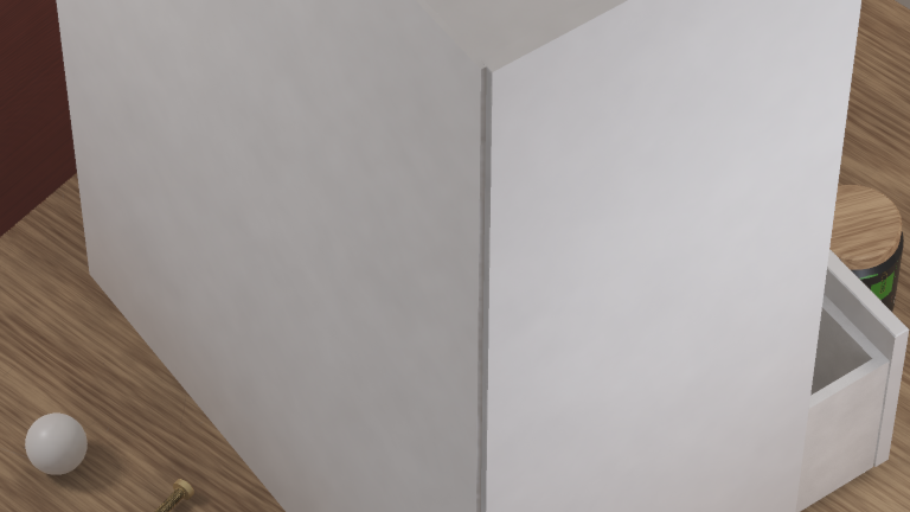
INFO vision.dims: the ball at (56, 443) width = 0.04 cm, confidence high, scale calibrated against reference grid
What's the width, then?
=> It looks closer to 0.04 meters, so I'd double-check that 0.04 cm.
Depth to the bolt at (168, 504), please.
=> around 2.56 meters
